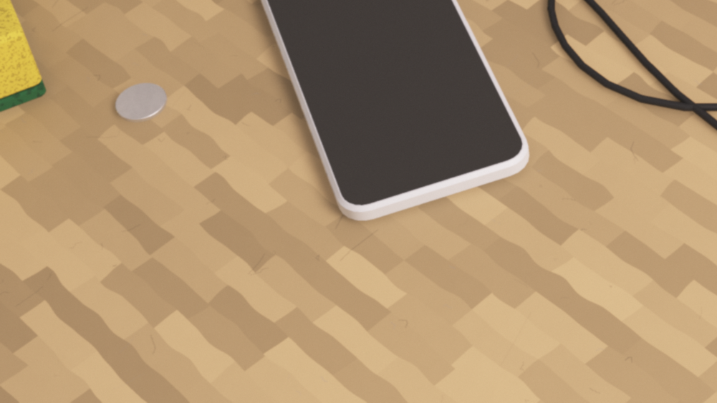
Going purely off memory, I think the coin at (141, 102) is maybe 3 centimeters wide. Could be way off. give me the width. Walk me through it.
Distance ≈ 73.5 cm
Edges: (116, 110), (166, 94)
Size in pixels = √((166 − 116)² + (110 − 94)²) = 52 px
Focal length ≈ 1780 px
True size = distance × size in pixels ÷ focal length = 73.5 × 52 ÷ 1780 = 2.1 cm
